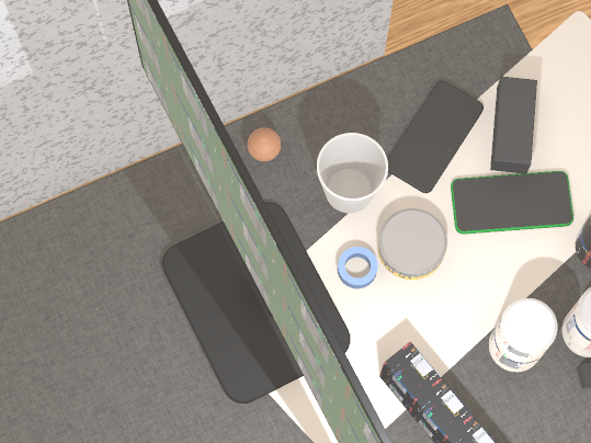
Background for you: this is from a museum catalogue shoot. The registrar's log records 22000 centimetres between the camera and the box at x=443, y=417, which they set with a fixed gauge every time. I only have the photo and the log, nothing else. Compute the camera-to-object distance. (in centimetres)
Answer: Roughly 185 centimetres. The 22000 centimetres figure must have the wrong number or unit.
